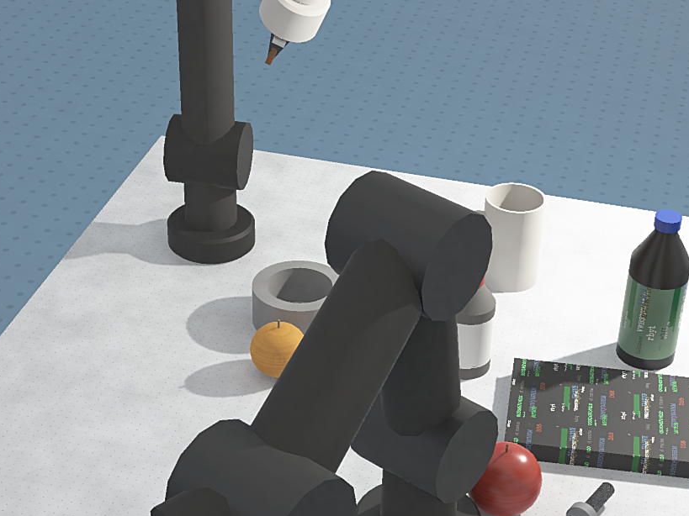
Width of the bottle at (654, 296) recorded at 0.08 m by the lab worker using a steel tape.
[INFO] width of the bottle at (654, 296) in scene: 0.08 m.
